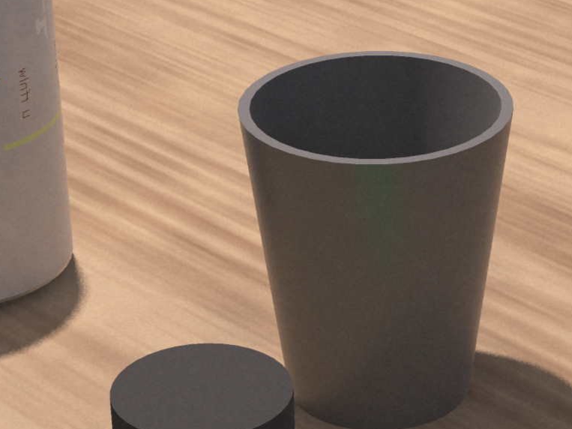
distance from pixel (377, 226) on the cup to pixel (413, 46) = 28 cm
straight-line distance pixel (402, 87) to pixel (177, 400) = 25 cm
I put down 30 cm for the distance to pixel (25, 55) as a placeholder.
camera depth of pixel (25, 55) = 63 cm
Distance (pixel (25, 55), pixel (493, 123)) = 13 cm
